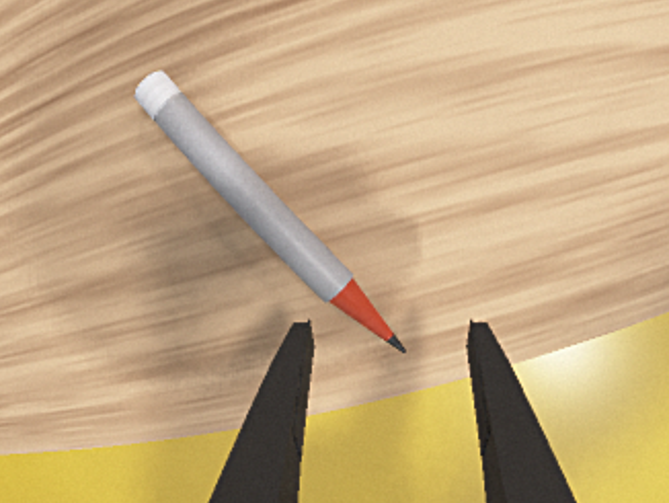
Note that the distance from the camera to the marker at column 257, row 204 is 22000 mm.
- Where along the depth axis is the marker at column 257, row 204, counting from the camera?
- It looks closer to 163 mm, so I'd double-check that 22000 mm.
